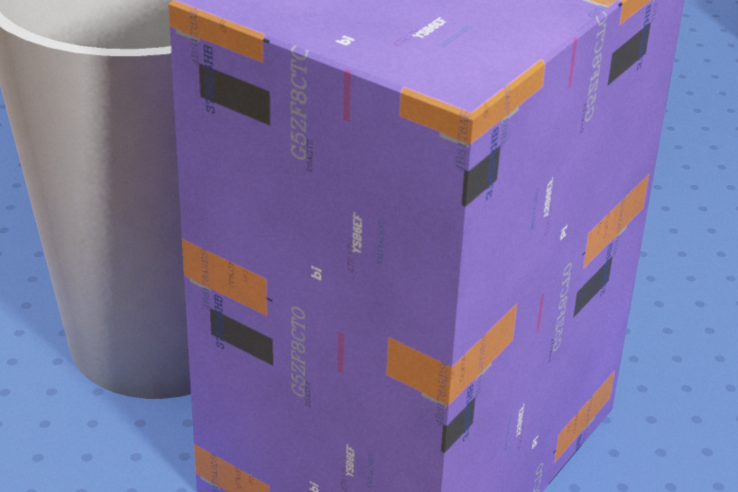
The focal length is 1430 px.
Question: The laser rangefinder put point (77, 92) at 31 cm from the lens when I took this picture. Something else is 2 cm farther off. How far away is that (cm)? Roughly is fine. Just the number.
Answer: 33

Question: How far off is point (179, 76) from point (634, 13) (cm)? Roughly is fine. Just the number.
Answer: 9

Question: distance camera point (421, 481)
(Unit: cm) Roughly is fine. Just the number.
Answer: 29

